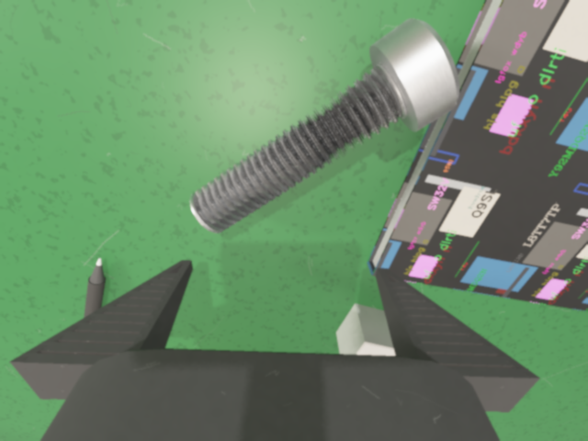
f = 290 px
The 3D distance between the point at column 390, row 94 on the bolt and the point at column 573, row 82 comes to 7 cm.
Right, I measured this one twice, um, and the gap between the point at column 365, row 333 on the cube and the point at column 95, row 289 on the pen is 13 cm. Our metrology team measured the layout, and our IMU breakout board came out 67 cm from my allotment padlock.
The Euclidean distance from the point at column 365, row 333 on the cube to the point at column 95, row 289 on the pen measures 13 cm.
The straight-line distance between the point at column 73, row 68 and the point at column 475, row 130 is 14 cm.
